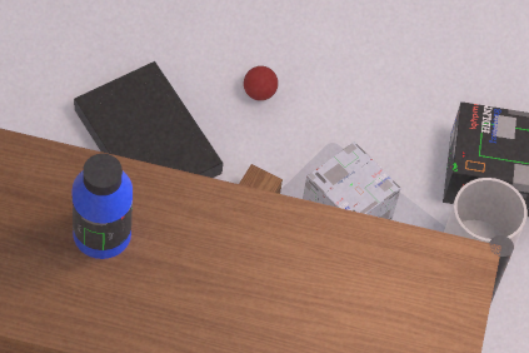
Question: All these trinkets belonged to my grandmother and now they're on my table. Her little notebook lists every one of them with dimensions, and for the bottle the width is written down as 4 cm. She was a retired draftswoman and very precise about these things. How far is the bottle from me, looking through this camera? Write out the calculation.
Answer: Actual span = 4.0 cm, as given
Edge pixels: (73, 206), (131, 206)
Span in pixels = 131 - 73 = 58 px
Focal length ≈ 1910 px
Depth = focal length * actual span / span in pixels = 1910 * 4.0 / 58 = 131.7 cm
